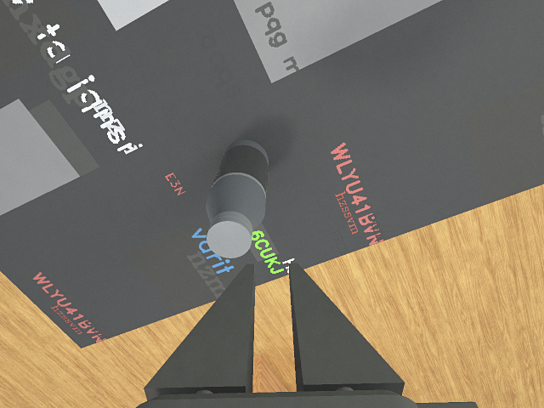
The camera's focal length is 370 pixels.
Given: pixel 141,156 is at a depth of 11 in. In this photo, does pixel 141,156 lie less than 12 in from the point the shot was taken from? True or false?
True
